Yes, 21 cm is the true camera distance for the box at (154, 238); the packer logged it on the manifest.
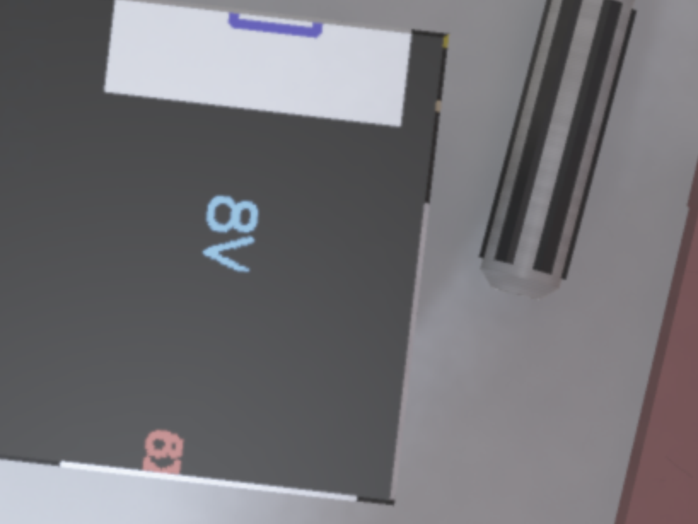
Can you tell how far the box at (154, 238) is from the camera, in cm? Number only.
21
